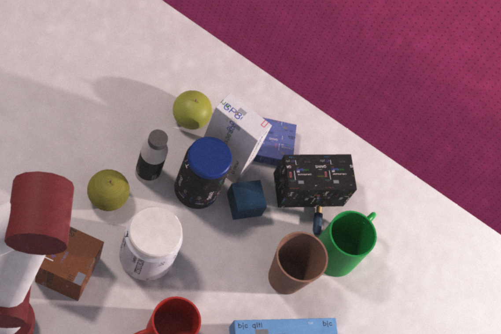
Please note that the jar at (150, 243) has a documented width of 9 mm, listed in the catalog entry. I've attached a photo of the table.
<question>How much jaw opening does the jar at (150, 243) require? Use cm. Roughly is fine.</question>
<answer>It looks closer to 9 cm, so I'd double-check that 9 mm.</answer>
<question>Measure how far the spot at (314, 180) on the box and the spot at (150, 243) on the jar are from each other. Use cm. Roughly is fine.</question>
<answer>31 cm</answer>
